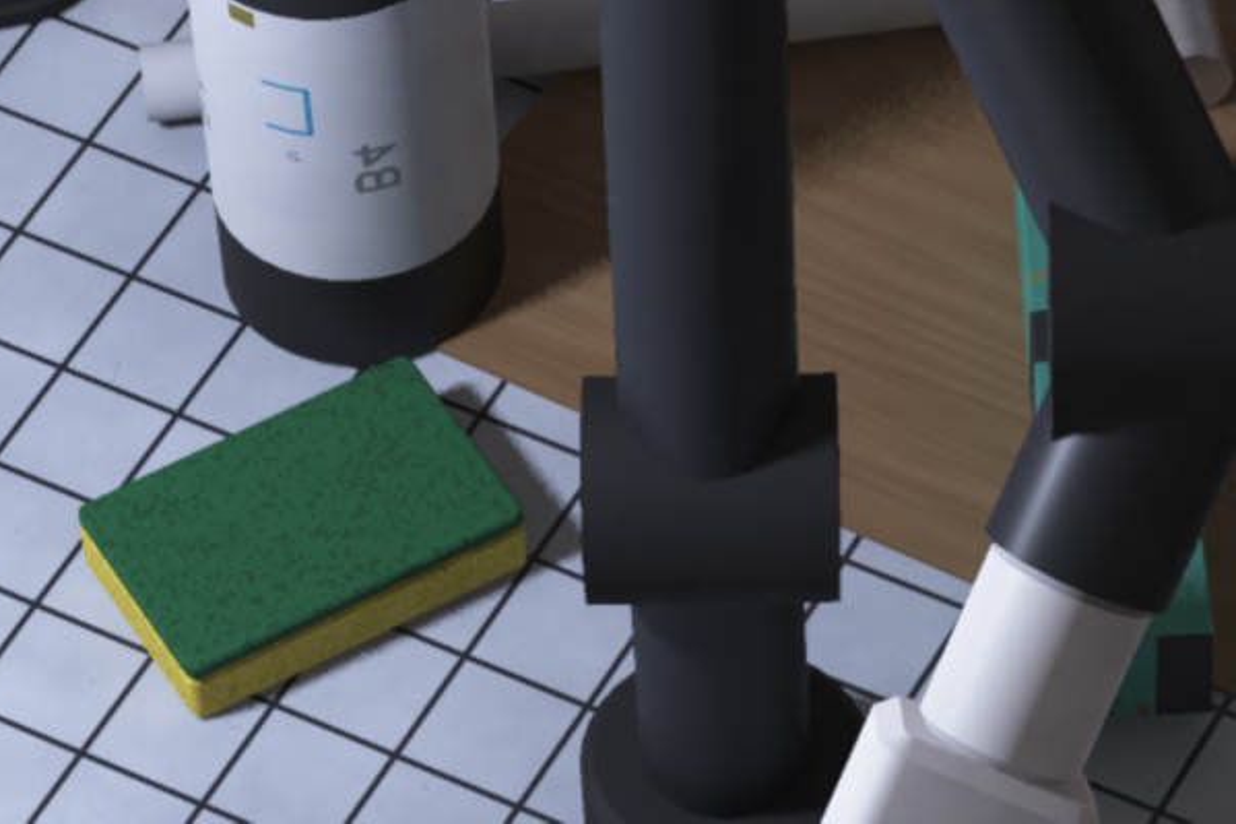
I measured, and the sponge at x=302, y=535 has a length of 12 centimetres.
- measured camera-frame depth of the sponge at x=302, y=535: 234 centimetres
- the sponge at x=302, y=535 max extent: 12 centimetres
